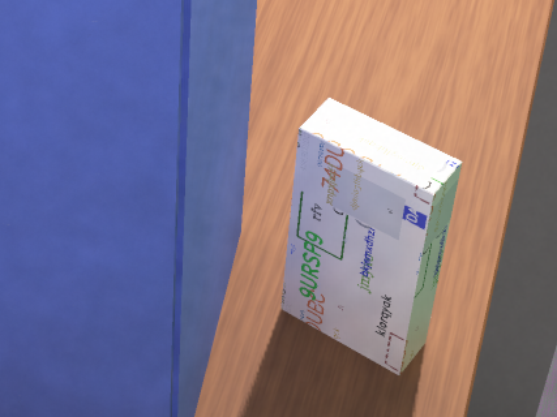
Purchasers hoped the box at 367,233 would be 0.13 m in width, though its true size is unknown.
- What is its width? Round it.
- 0.1 m
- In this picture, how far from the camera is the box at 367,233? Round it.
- 0.99 m
